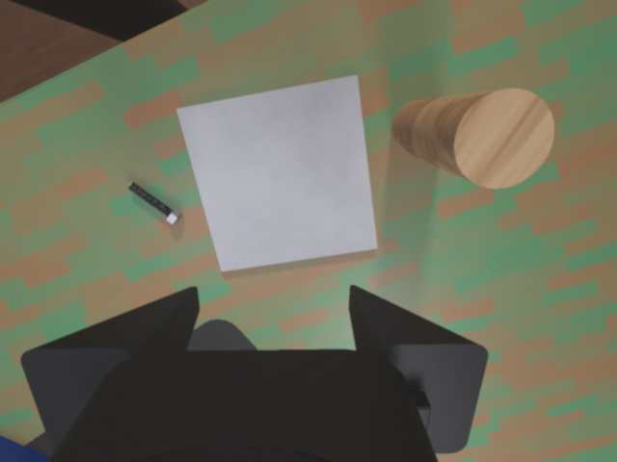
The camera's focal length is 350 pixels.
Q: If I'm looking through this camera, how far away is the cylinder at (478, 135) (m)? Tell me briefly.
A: The depth is 0.09 metres.
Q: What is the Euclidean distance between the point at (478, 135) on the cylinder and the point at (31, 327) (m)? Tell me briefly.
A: Roughly 0.259 metres.
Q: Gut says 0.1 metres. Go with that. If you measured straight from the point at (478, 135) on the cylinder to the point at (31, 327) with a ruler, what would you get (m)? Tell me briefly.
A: About 0.259 metres.
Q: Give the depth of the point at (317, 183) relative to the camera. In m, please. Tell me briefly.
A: Around 0.173 metres.
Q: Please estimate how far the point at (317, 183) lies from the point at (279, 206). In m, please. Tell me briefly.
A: It comes to 0.023 metres.
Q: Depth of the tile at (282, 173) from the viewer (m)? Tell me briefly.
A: Roughly 0.172 metres.
